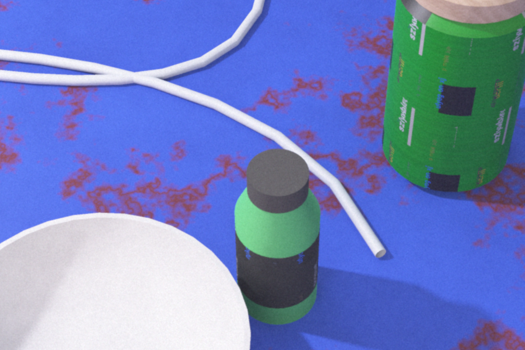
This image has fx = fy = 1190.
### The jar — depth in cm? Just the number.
59.9

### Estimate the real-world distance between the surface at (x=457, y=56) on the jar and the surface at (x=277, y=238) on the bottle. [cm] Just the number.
13

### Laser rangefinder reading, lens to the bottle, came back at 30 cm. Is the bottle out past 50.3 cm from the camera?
no

